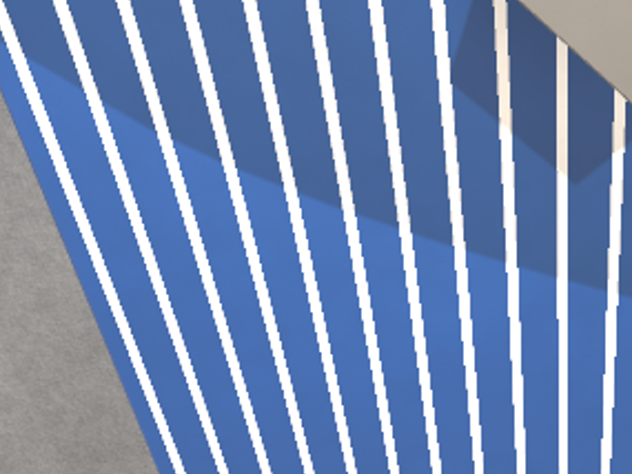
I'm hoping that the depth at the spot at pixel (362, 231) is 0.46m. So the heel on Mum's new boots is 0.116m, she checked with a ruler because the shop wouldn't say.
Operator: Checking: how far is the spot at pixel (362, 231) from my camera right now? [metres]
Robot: 0.394
